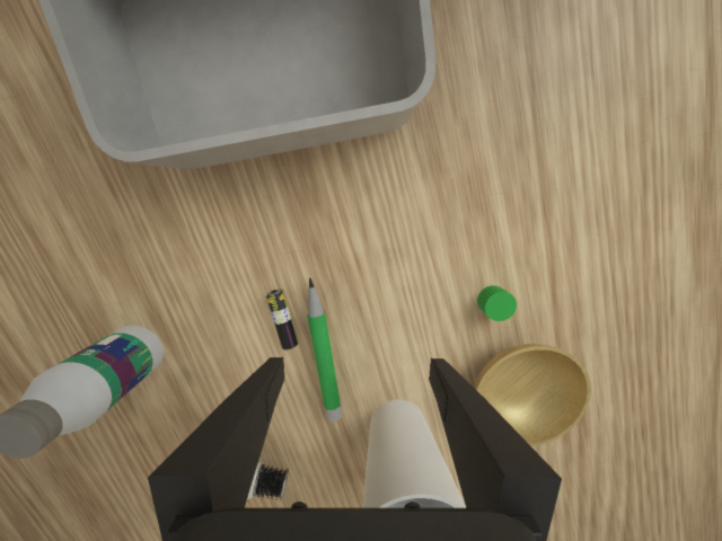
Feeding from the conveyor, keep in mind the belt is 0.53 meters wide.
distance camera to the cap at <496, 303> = 0.25 meters
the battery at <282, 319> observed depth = 0.25 meters
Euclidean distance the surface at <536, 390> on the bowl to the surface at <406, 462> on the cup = 0.15 meters
